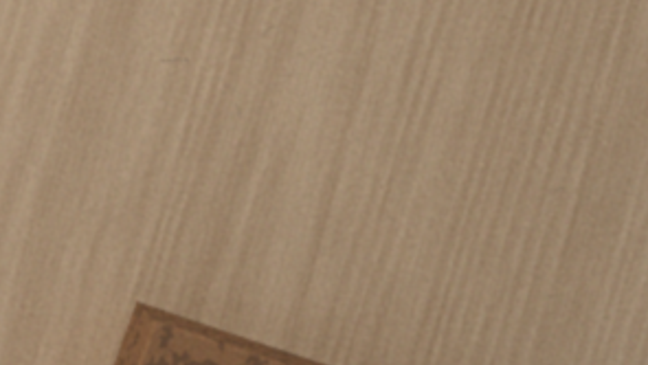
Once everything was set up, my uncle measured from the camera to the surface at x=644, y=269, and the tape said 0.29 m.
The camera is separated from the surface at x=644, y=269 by 0.29 m.
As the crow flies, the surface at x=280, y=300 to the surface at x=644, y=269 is 0.112 m.
